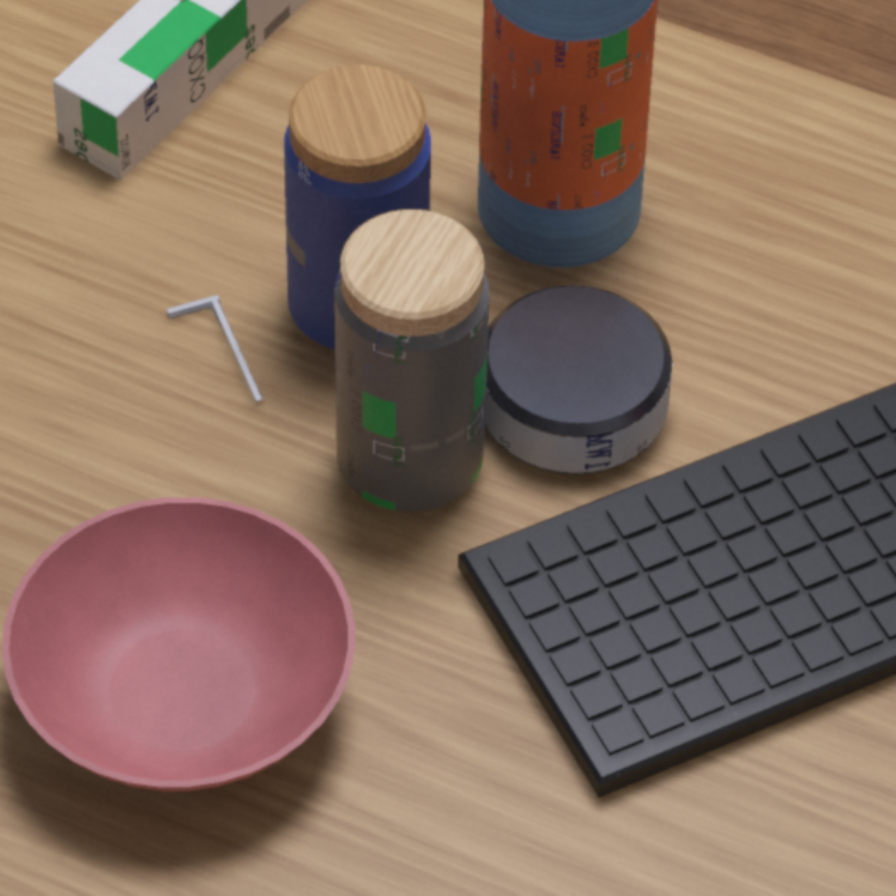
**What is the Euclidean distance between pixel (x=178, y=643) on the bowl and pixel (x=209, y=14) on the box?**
Measured in 3D, the distance from pixel (x=178, y=643) on the bowl to pixel (x=209, y=14) on the box is 1.1 feet.

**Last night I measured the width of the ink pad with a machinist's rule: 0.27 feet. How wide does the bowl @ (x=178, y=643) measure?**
The width of the bowl @ (x=178, y=643) is 0.5 feet.

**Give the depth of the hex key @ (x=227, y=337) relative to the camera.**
The z-distance from the camera to the hex key @ (x=227, y=337) is 6 feet.

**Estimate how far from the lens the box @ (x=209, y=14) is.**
The z-distance from the camera to the box @ (x=209, y=14) is 6.2 feet.

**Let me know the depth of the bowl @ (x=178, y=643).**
The bowl @ (x=178, y=643) has a depth from the camera of 5.6 feet.

